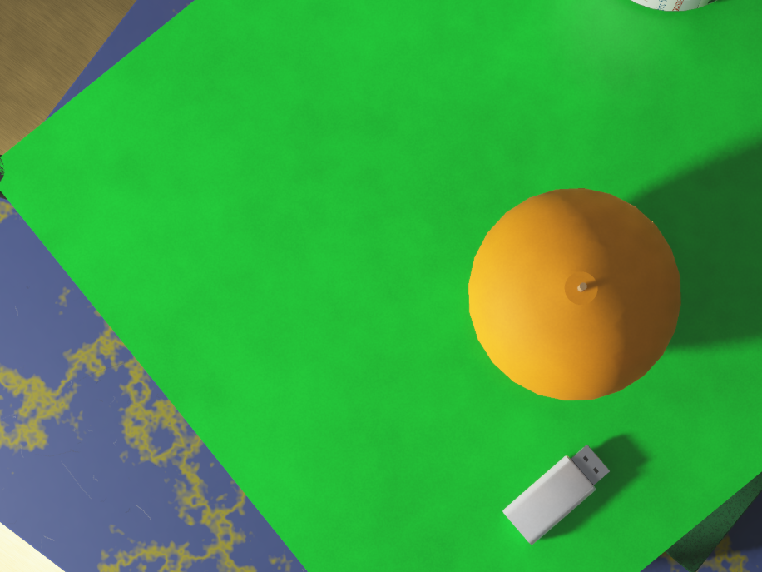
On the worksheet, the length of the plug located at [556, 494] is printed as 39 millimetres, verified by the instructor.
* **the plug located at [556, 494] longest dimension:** 39 millimetres
